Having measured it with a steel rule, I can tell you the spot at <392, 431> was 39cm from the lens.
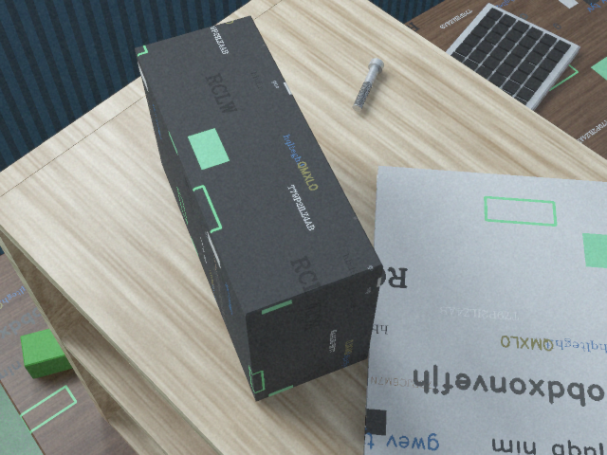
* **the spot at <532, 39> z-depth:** 102cm.
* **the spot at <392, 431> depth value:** 39cm.
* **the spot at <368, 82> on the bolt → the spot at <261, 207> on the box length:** 18cm.
